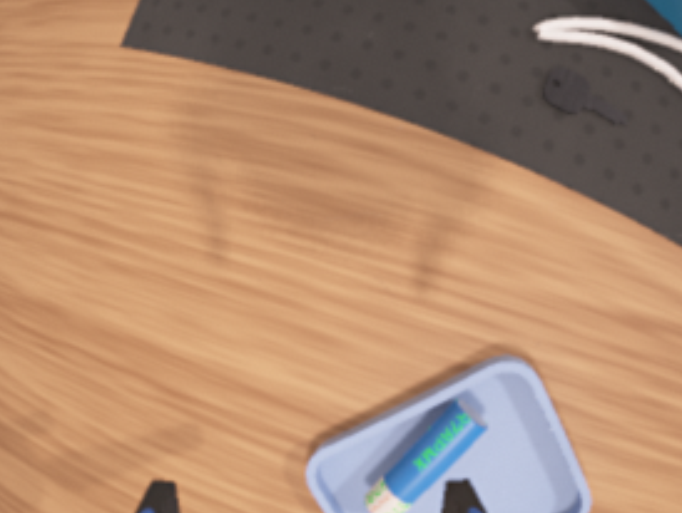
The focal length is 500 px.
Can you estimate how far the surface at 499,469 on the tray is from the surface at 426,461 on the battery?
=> Around 4.5 centimeters
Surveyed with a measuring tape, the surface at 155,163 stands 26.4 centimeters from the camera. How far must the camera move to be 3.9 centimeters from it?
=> 22.5 centimeters
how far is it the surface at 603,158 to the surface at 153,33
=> Around 25.4 centimeters
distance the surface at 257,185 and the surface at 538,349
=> Around 16.3 centimeters
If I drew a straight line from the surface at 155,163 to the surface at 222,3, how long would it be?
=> Around 9.9 centimeters
